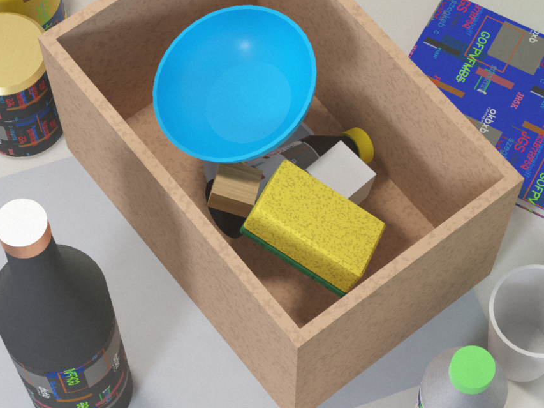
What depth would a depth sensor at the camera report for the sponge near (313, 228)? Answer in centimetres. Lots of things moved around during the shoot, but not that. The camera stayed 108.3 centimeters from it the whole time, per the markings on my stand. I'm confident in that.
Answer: 108.3 centimeters
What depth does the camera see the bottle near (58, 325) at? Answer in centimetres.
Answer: about 97.9 centimeters
